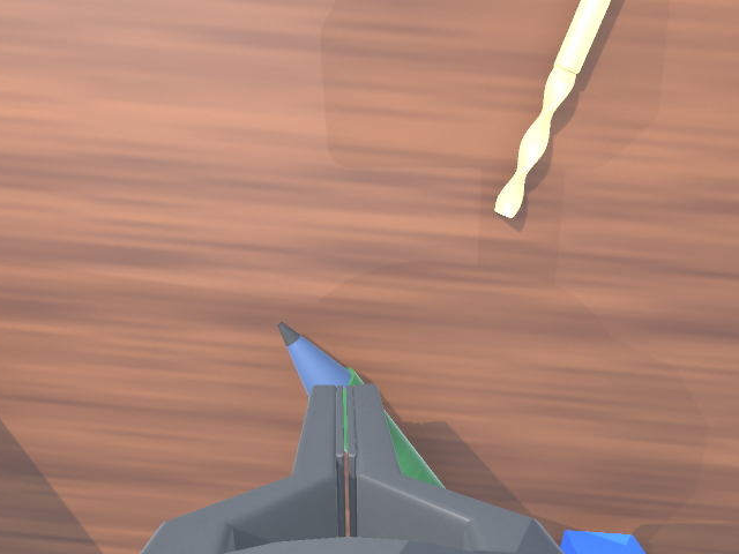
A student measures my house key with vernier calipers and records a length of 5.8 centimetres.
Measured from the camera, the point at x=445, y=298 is 12.8 centimetres away.
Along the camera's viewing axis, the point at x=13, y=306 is 12.3 centimetres out.
